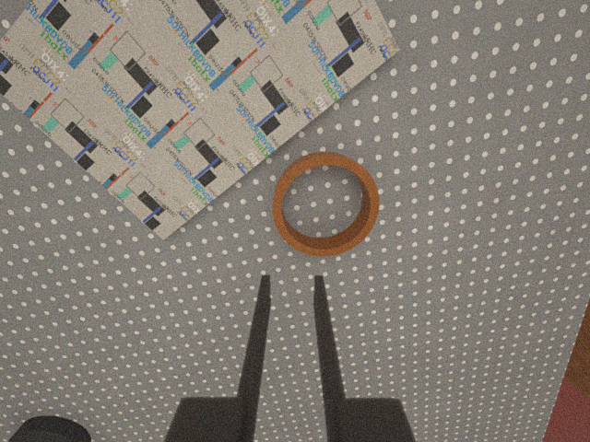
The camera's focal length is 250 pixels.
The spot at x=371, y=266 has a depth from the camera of 262 mm.
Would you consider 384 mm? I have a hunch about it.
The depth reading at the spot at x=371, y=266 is 262 mm.
